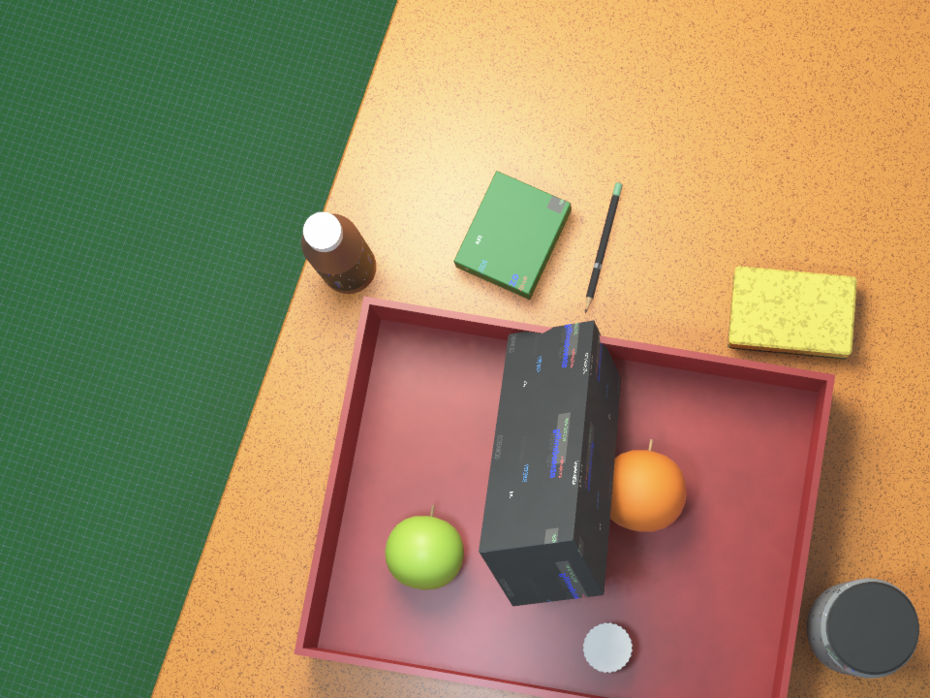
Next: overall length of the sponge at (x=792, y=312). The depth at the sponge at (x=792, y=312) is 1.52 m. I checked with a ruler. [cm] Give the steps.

Depth ~ 152.0 cm (as stated)
Opposite edges: (730, 307), (854, 318)
Size in pixels = sqrt((854 - 730)**2 + (318 - 307)**2) = 124 px
Focal length ~ 1760 px
True size = depth * size in pixels / focal length = 152.0 * 124 / 1760 = 10.7 cm
